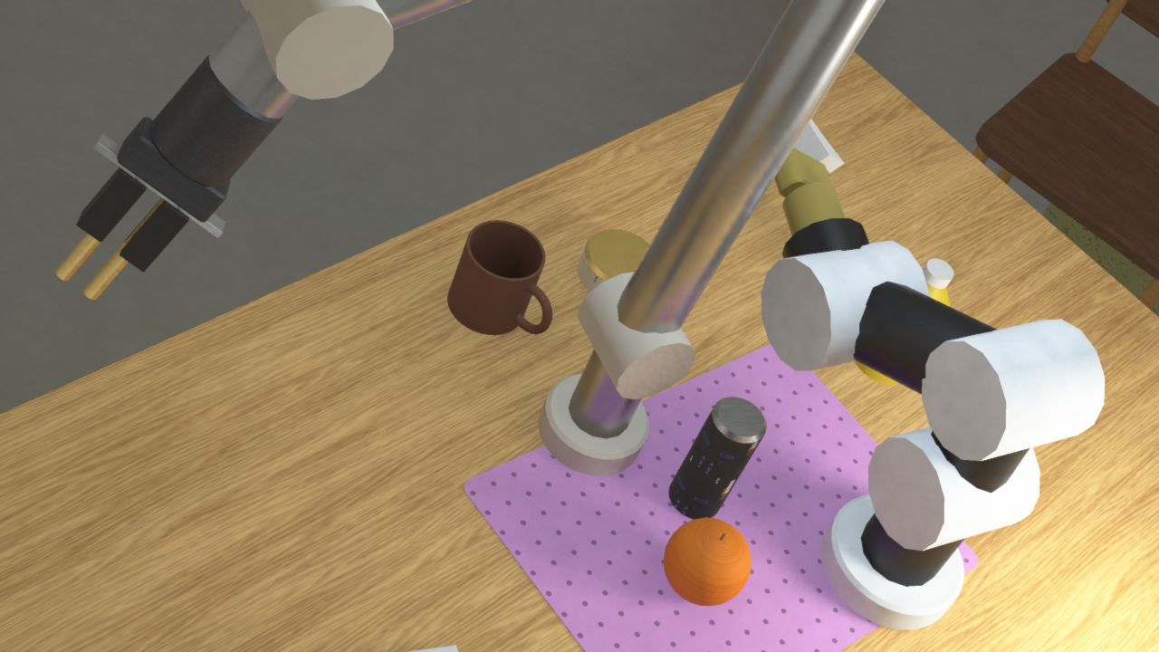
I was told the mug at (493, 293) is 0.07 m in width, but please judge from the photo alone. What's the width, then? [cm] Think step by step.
Depth ≈ 170.7 cm
Opposite edges: (453, 278), (539, 276)
Apparent span = sqrt((539 - 453)^2 + (278 - 276)^2) = 86 px
Focal length ≈ 1730 px
Physical span = depth * apparent span / focal length = 170.7 * 86 / 1730 = 8.5 cm
